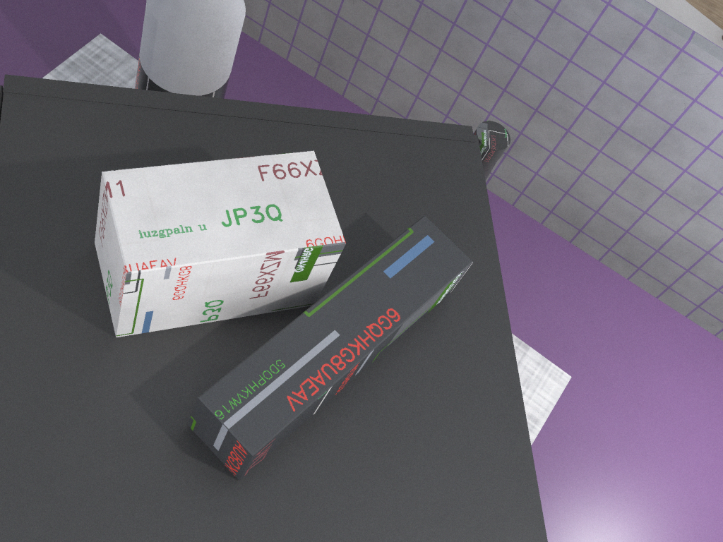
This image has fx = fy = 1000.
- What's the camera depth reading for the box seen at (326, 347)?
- ~55.5 centimeters
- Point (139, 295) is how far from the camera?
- ~53 centimeters
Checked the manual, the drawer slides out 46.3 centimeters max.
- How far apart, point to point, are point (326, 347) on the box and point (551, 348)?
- ~59.9 centimeters
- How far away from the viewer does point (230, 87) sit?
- ~116.2 centimeters
